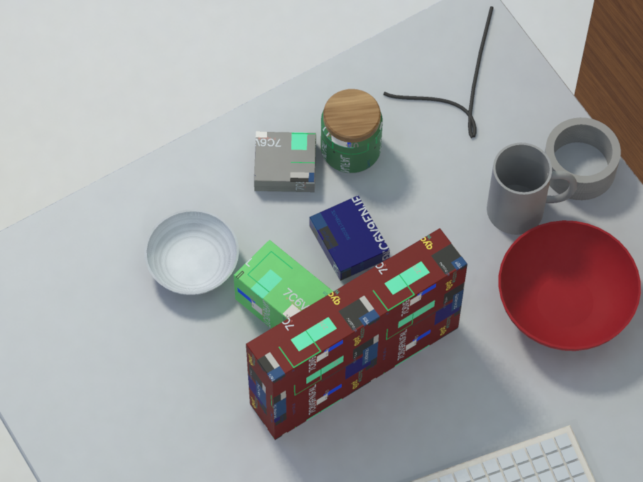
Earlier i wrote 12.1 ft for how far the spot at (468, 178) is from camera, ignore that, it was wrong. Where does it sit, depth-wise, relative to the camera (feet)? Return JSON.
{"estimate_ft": 9.3}

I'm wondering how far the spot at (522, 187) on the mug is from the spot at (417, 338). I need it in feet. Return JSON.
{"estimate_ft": 0.9}

